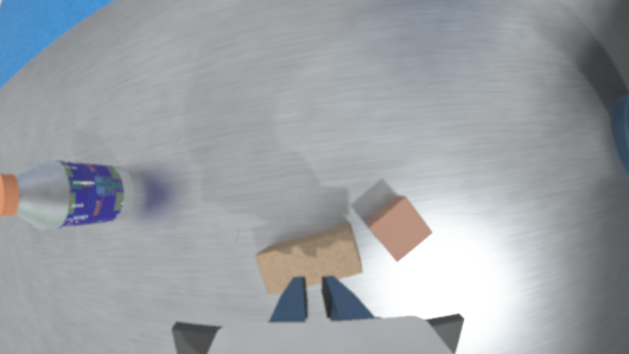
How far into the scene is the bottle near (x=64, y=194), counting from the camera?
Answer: 149mm
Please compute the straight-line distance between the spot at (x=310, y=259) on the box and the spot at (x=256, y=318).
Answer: 87mm
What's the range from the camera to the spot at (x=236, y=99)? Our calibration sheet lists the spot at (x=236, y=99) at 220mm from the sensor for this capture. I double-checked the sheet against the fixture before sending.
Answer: 220mm
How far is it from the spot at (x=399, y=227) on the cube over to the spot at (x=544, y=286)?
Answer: 164mm
